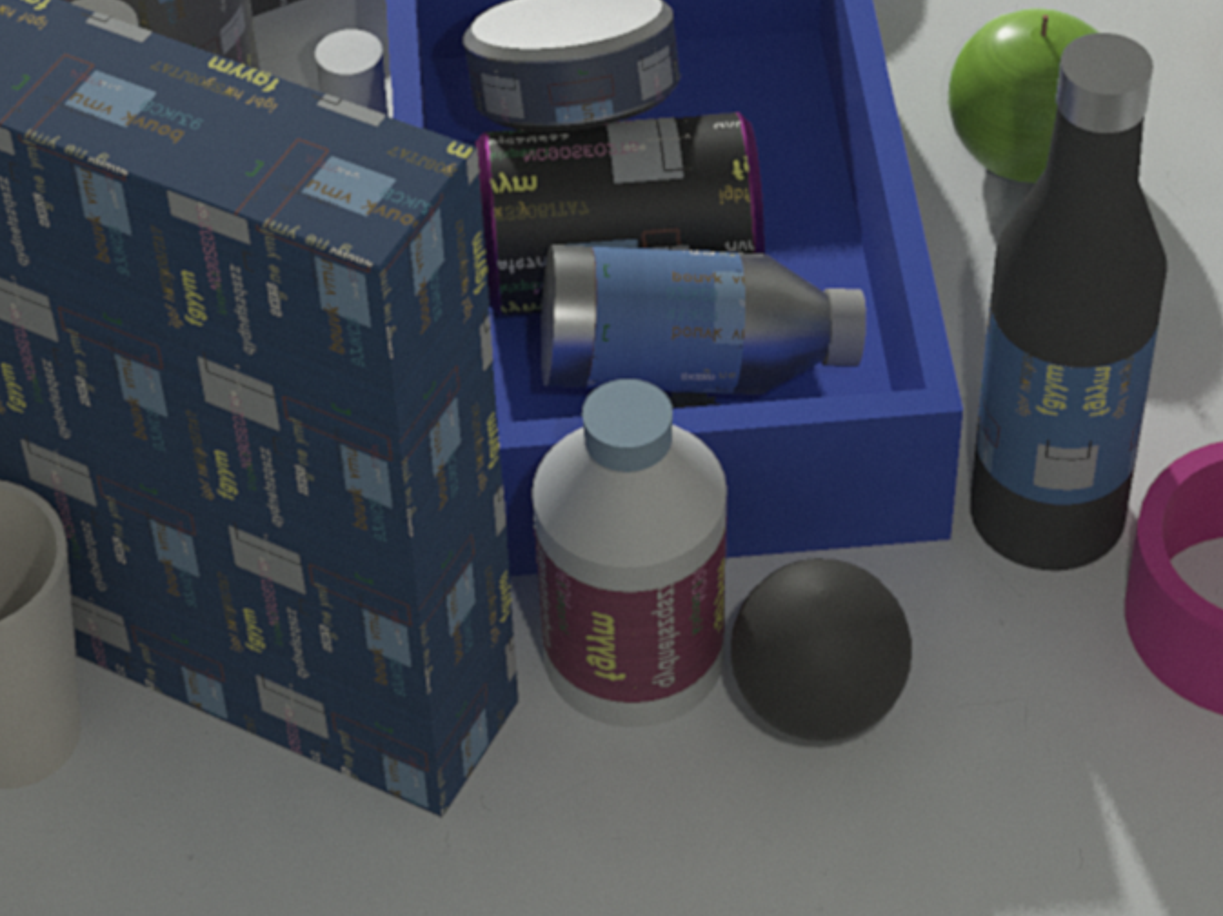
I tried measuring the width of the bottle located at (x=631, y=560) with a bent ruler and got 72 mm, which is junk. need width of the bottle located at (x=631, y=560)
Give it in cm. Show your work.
Distance ≈ 103.4 cm
Edge pixels: (538, 558), (723, 548)
Span in the image = √((723 - 538)² + (558 - 548)²) = 185 px
Focal length ≈ 3000 px
Physical span = distance · span in the image / focal length = 103.4 · 185 / 3000 = 6.4 cm
